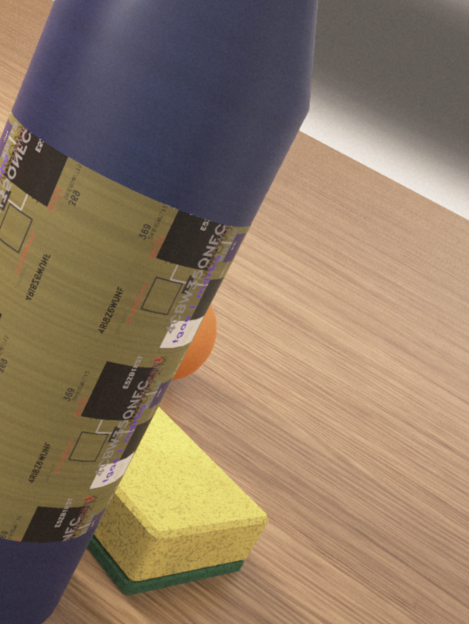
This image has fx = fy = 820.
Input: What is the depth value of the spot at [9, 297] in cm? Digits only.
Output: 21.6
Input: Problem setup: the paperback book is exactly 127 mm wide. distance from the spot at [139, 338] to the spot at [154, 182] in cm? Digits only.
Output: 4.4
